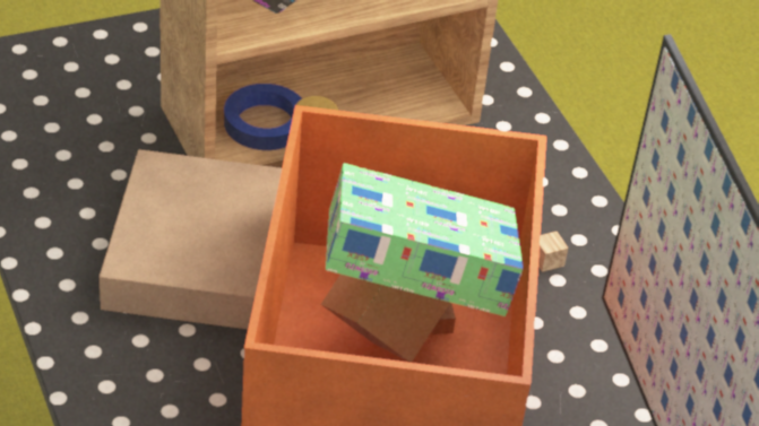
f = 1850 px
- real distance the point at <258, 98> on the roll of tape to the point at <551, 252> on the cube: 47cm.
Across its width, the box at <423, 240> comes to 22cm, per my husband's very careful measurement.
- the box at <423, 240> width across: 22cm.
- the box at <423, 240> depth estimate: 198cm.
